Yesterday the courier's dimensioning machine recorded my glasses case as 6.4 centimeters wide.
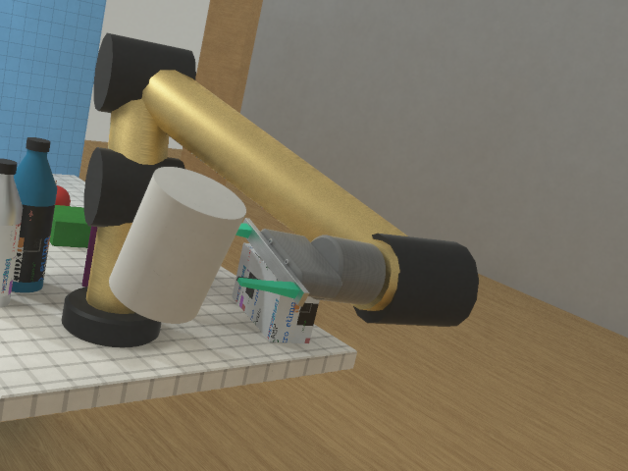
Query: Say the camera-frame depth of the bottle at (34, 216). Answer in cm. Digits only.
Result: 99.1
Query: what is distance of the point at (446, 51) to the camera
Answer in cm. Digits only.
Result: 464.7
